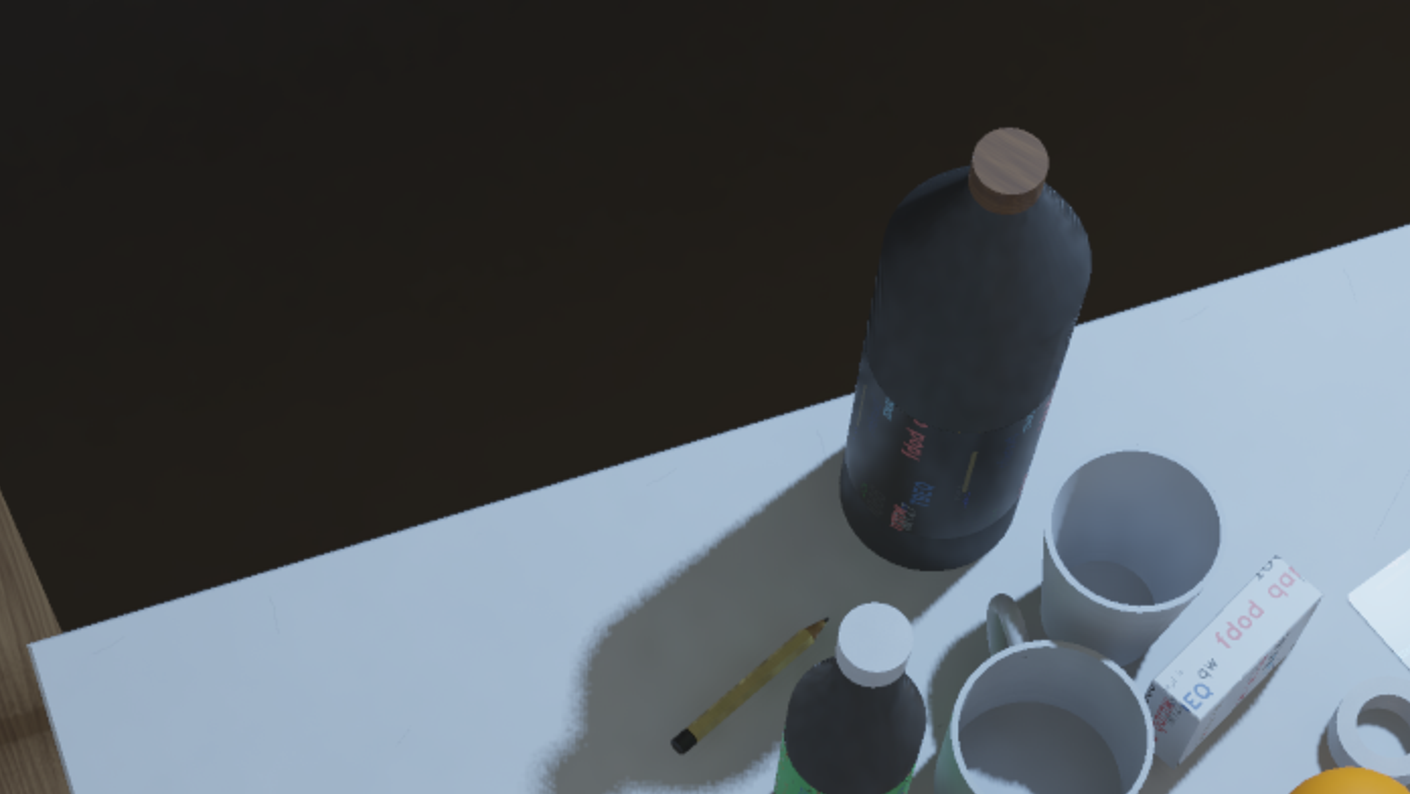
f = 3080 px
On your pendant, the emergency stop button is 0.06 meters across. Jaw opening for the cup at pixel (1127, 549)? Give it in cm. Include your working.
Distance ≈ 143.0 cm
Edge pixels: (1046, 521), (1207, 583)
Span in the image = √((1207 − 1046)² + (583 − 521)²) = 173 px
Real span = distance × span in the image ÷ focal length = 143.0 × 173 ÷ 3080 = 8.0 cm
